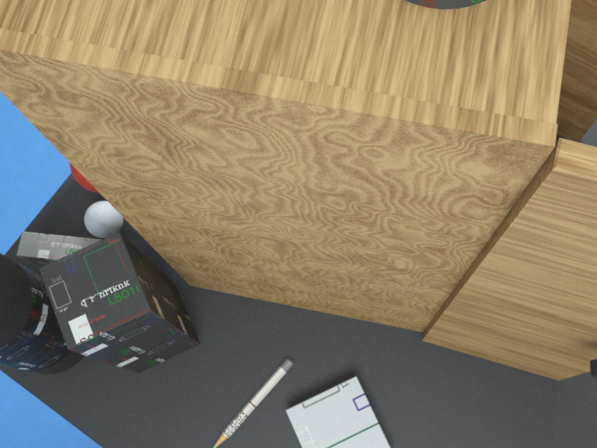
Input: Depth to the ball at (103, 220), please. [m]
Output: 0.74
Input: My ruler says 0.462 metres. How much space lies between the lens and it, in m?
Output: 0.462
